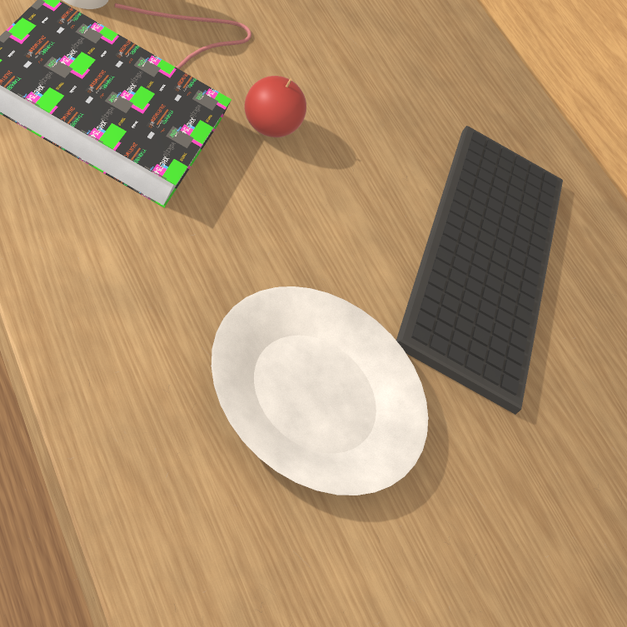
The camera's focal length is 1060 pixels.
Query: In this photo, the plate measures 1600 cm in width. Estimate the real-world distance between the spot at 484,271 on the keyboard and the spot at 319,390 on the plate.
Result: about 26.1 cm
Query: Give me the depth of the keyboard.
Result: about 107.7 cm
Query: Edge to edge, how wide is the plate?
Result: It looks closer to 20 cm, so I'd double-check that 1600 cm.
